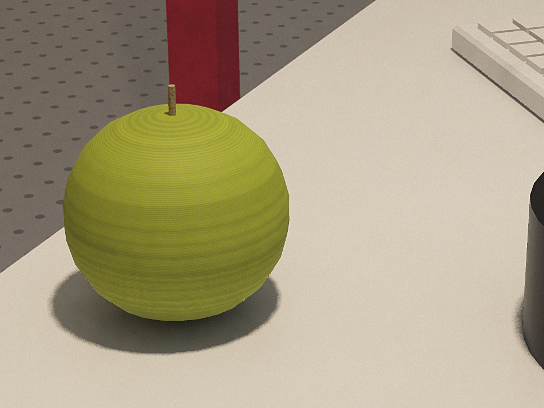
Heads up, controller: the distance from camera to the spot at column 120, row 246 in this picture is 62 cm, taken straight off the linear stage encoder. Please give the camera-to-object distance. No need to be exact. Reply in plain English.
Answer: The z-distance from the camera to the spot at column 120, row 246 is 62 cm.
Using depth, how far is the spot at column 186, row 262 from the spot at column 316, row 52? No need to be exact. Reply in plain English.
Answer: Going straight from the spot at column 186, row 262 to the spot at column 316, row 52 covers 39 cm.
